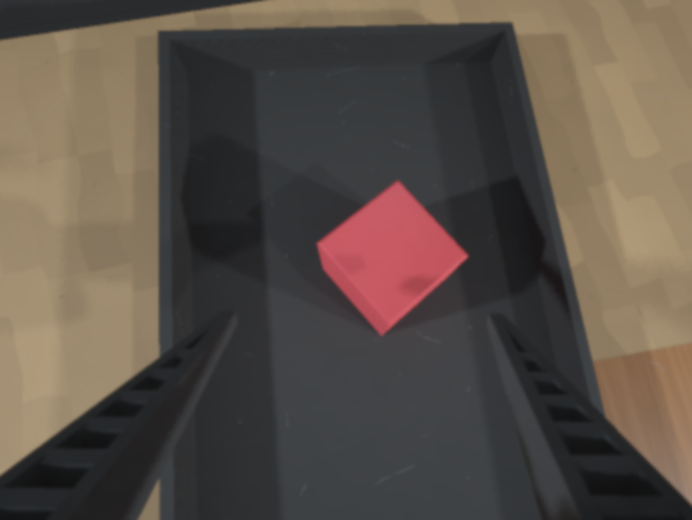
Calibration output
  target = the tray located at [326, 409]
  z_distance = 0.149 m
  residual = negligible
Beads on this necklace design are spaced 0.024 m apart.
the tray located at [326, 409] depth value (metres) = 0.149
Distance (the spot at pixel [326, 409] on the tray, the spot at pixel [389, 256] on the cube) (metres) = 0.064
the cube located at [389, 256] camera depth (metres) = 0.128
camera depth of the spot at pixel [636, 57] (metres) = 0.195
